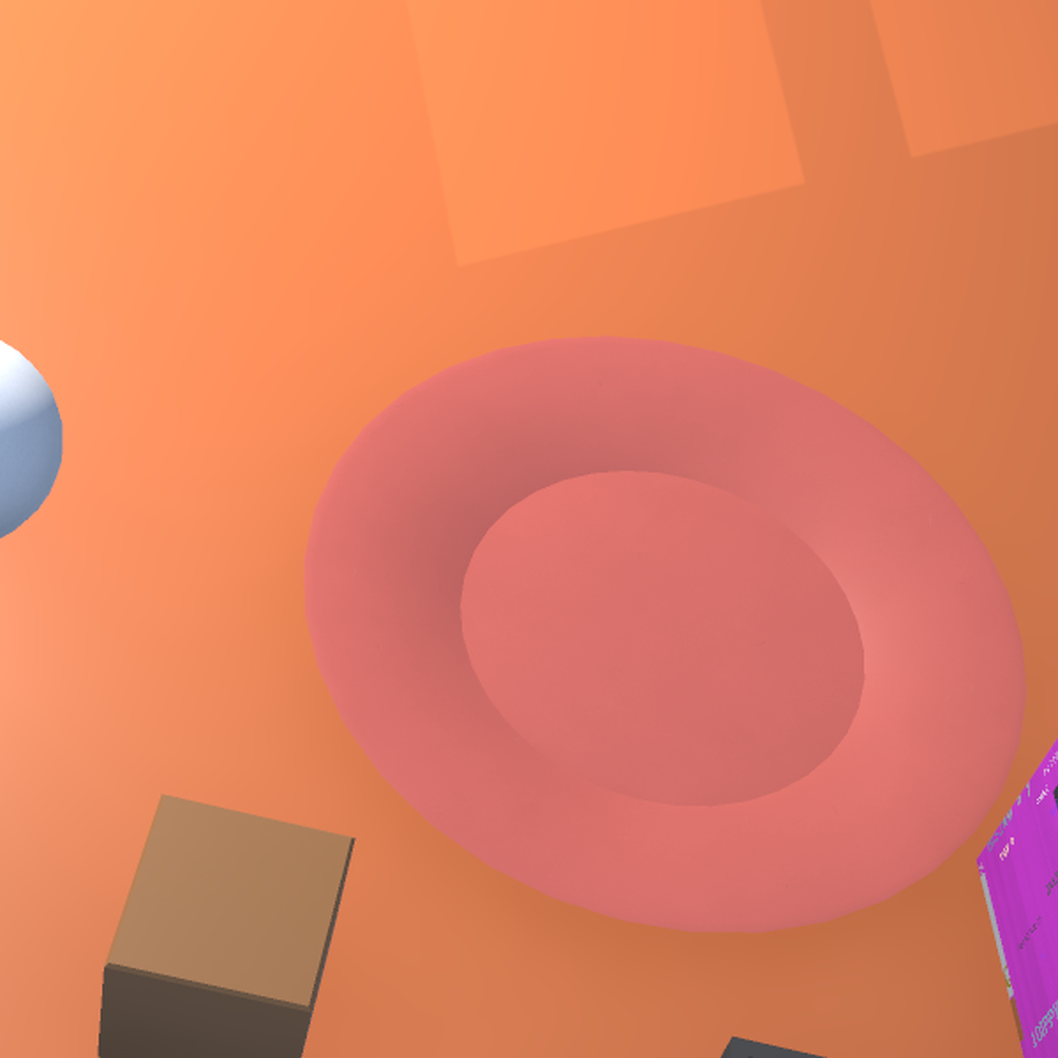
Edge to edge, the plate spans 20 cm.
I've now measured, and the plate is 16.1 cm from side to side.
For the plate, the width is 16.1 cm.
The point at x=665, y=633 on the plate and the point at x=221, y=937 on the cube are 13.9 cm apart.
